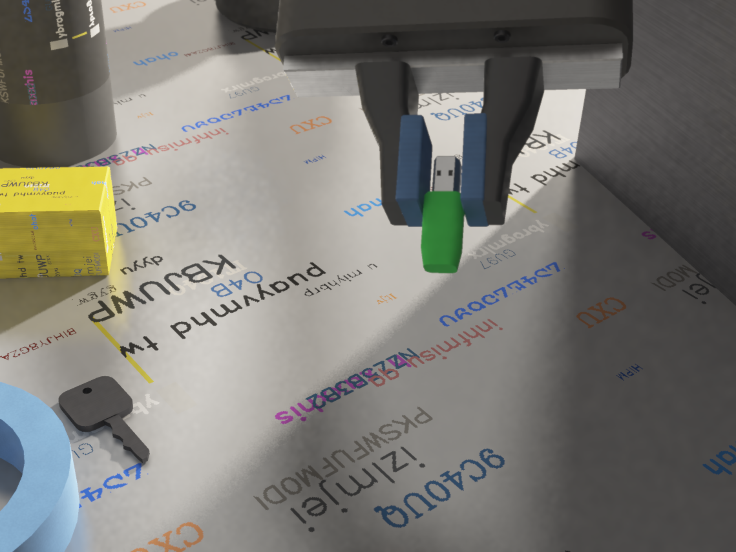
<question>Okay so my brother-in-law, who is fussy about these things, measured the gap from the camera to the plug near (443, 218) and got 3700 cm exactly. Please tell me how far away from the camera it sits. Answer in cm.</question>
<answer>It looks closer to 30.5 cm, so I'd double-check that 3700 cm.</answer>
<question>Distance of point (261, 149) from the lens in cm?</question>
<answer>62.6 cm</answer>
